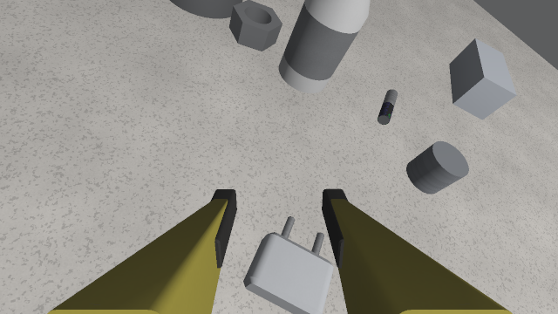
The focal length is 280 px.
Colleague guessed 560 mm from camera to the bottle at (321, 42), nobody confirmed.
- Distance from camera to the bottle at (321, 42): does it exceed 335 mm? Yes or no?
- no
